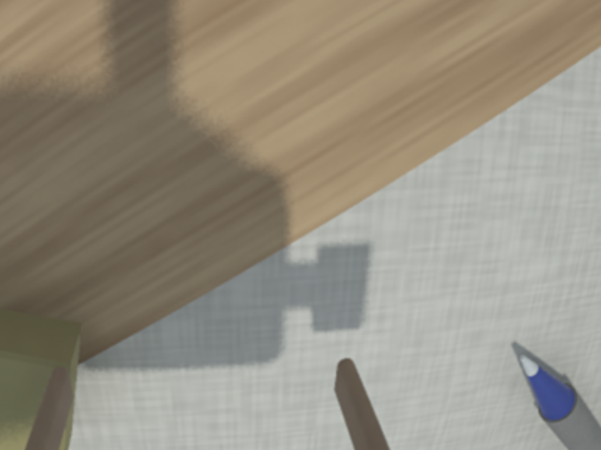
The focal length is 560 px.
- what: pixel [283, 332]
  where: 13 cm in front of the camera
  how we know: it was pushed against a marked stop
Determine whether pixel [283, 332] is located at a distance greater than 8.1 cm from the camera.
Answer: Yep.
